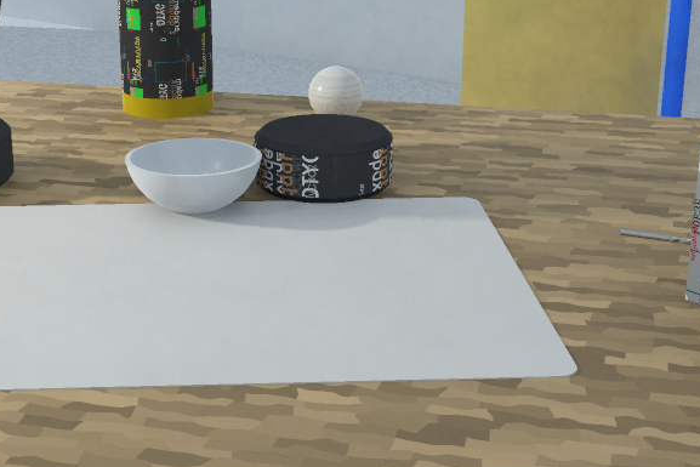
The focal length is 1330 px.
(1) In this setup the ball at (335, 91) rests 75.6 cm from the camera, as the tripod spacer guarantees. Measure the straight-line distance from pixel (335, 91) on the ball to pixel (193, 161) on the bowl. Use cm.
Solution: 13.6
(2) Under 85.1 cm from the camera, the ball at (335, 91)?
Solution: Yes
